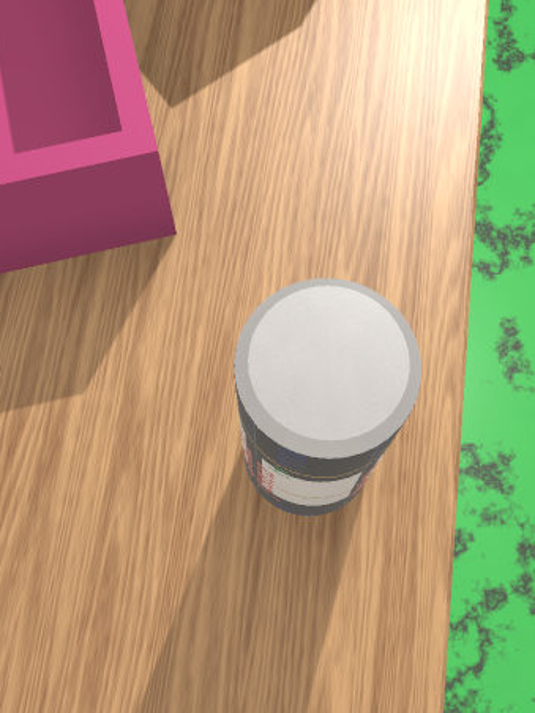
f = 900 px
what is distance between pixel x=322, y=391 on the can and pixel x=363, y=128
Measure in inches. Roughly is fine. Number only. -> 8
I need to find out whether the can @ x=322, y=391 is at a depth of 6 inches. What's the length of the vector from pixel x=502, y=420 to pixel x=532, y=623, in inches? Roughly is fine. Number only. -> 10
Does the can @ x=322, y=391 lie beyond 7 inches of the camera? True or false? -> true
